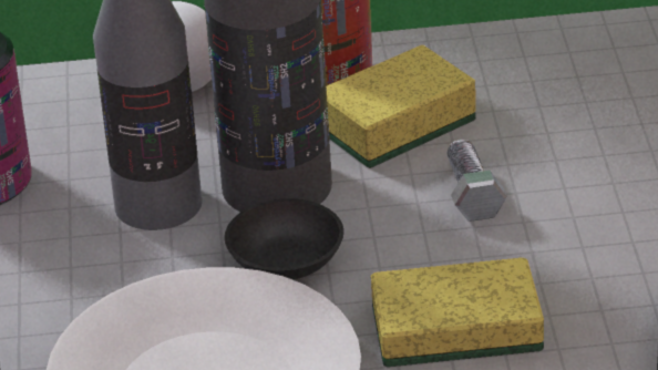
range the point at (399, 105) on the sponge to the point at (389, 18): 0.48 metres.
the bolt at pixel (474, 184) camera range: 1.62 metres.
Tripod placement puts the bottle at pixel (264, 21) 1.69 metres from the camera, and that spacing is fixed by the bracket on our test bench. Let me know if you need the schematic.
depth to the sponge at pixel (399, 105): 1.83 metres.
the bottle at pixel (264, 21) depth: 1.69 metres.
